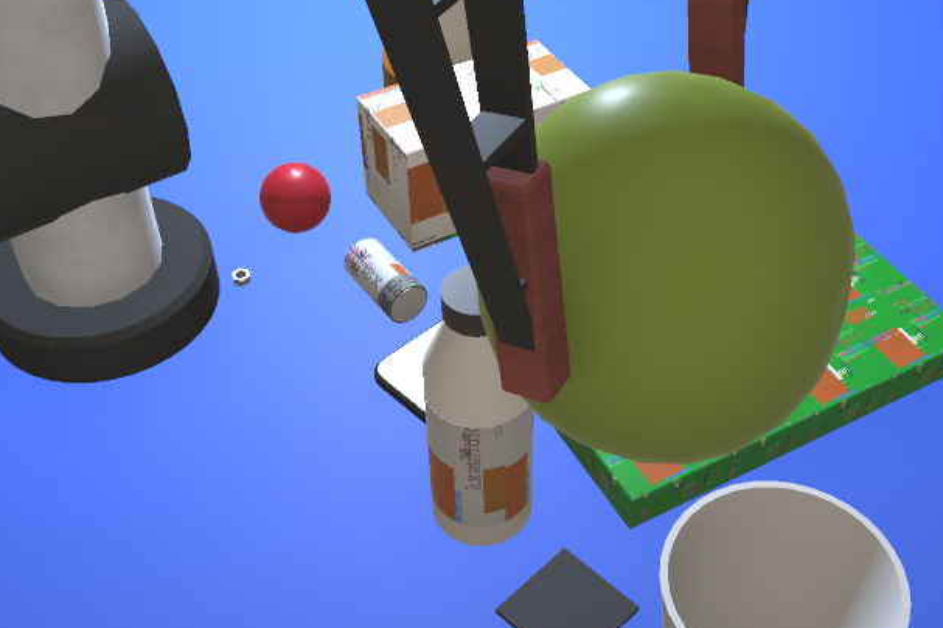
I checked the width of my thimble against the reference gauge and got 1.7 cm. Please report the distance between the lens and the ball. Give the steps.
Actual size ≈ 4.1 cm
Edge pixels: (260, 197), (330, 197)
Size in the image = 330 − 260 = 70 px
Focal length ≈ 1240 px
Distance from the camera = focal length × actual size ÷ size in the image = 1240 × 4.1 ÷ 70 = 72.6 cm
